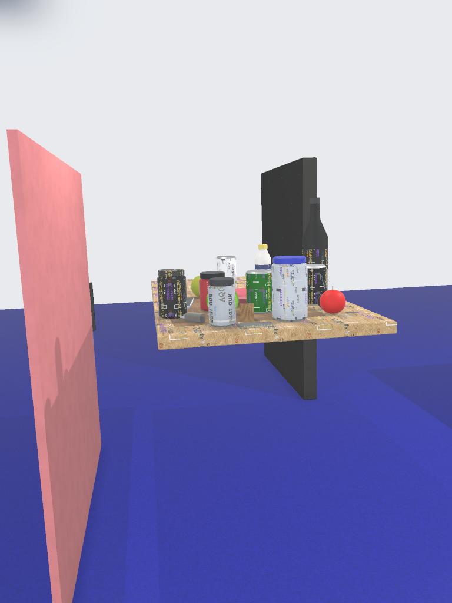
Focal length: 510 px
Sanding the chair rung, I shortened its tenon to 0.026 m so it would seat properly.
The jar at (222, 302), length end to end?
About 0.115 m
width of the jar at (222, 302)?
About 0.061 m
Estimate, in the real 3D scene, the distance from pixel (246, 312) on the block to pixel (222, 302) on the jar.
About 0.096 m
